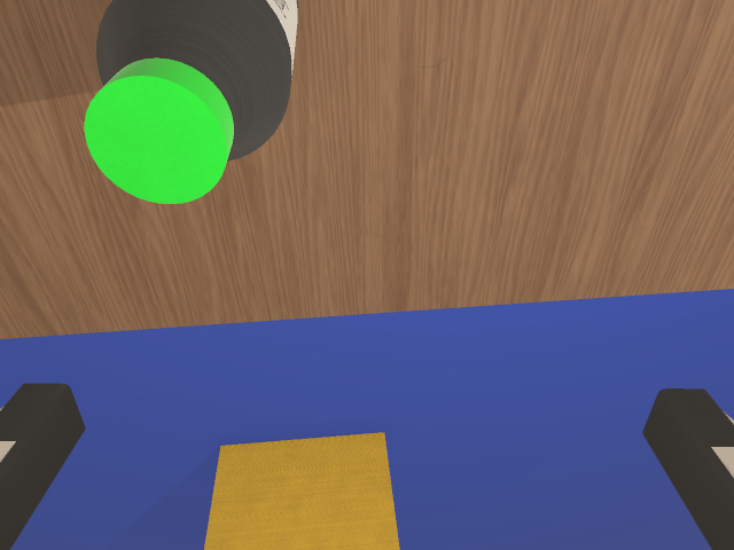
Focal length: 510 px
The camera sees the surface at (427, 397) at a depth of 1678 mm.
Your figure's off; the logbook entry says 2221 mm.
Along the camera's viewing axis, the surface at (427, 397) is 2221 mm out.
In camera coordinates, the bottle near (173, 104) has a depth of 144 mm.
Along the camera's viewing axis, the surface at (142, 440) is 2239 mm out.
